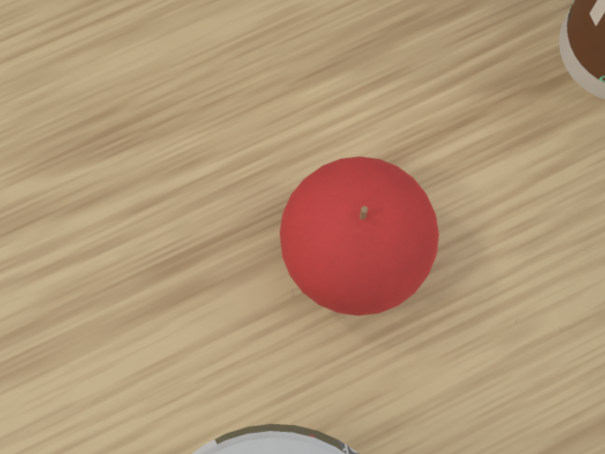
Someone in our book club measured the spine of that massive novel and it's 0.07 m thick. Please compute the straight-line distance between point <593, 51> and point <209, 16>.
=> About 0.178 m.
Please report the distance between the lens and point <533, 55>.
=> About 0.465 m.
